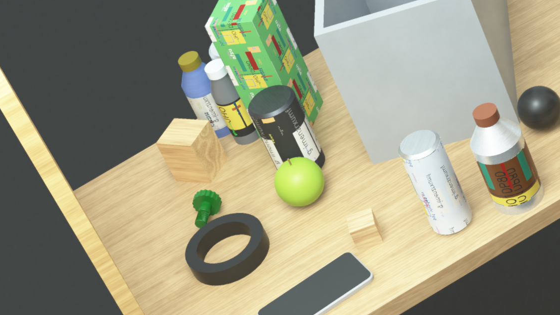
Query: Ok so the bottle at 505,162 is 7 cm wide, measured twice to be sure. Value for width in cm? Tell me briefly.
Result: The true width of the bottle at 505,162 is 7 cm.
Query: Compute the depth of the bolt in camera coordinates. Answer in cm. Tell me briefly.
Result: Seen from the camera, the bolt lies at a depth of 280 cm.
